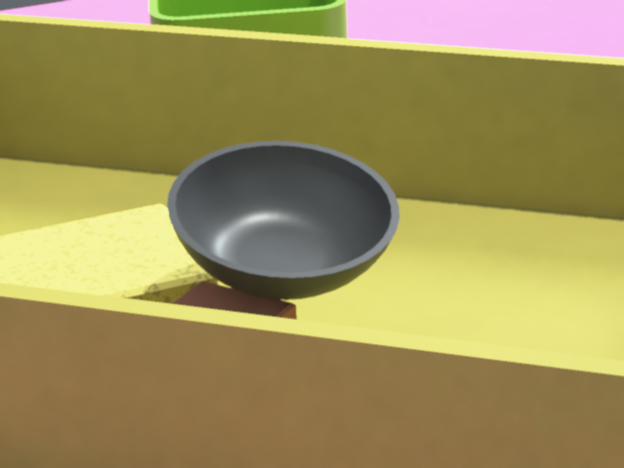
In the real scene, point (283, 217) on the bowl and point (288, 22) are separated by 0.213 m, point to point.
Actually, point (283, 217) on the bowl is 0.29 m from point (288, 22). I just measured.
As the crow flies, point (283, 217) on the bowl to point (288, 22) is 0.29 m.
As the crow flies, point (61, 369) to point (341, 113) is 0.343 m.
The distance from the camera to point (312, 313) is 0.907 m.
